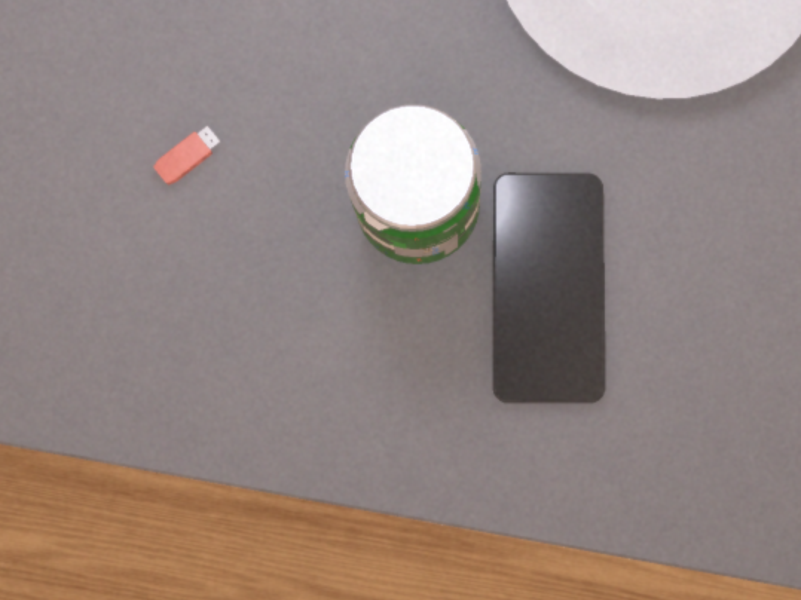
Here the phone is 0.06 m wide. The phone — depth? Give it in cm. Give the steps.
Physical size ≈ 6.0 cm (from the question)
Edges: (494, 288), (604, 288)
Apparent size = 604 − 494 = 110 px
Focal length ≈ 1760 px
Distance from the camera = focal length × physical size ÷ apparent size = 1760 × 6.0 ÷ 110 = 96.0 cm
